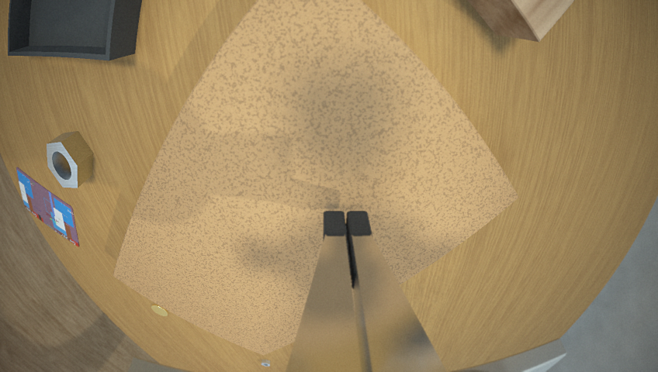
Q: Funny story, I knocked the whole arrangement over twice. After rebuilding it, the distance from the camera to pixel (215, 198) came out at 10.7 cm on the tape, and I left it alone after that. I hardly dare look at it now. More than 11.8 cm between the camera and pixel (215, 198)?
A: No
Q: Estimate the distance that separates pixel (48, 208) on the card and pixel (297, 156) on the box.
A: 21.4 cm
